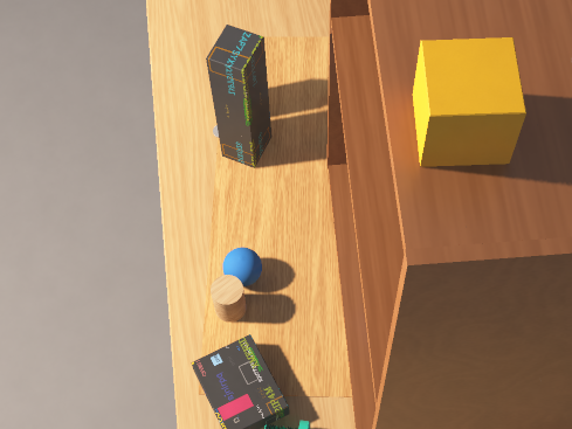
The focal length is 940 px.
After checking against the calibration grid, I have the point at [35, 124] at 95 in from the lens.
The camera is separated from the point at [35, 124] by 95 in.
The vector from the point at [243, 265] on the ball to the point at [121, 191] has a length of 46.6 in.
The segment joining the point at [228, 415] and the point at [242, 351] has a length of 3.2 in.
